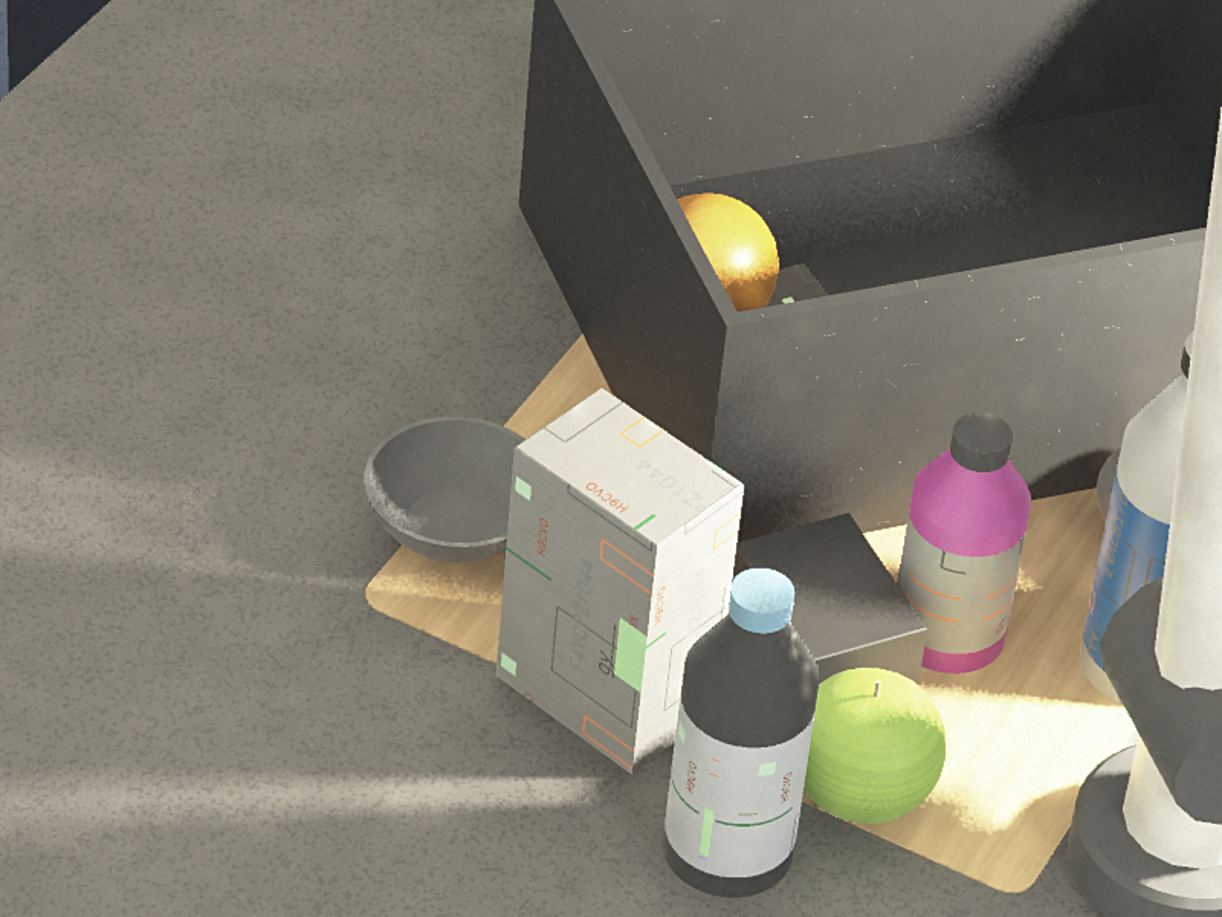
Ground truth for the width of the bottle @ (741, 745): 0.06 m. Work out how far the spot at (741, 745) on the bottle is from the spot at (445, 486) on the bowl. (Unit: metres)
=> 0.31 m
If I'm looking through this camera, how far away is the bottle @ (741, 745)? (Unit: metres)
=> 2.07 m
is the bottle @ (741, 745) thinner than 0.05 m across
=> no
